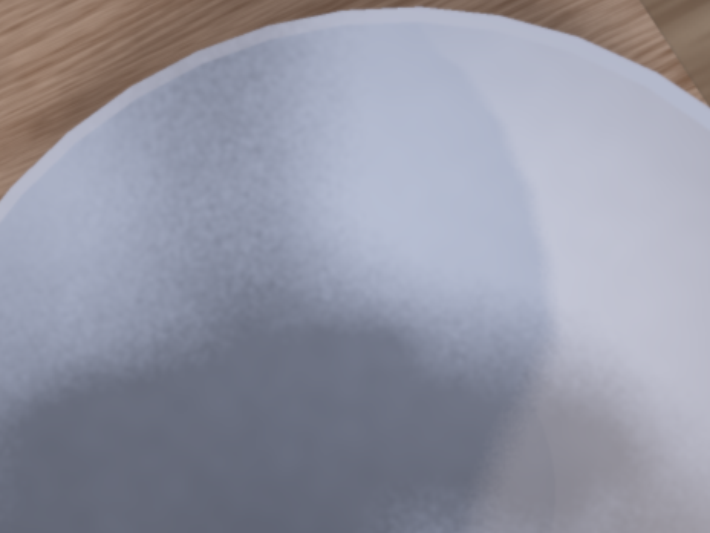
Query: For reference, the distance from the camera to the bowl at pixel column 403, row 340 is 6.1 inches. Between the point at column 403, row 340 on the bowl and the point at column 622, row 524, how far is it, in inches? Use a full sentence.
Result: Measured point to point, the point at column 403, row 340 on the bowl and the point at column 622, row 524 are 2.2 inches apart.
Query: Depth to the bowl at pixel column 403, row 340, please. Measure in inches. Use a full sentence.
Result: The depth of the bowl at pixel column 403, row 340 is 6.1 inches.
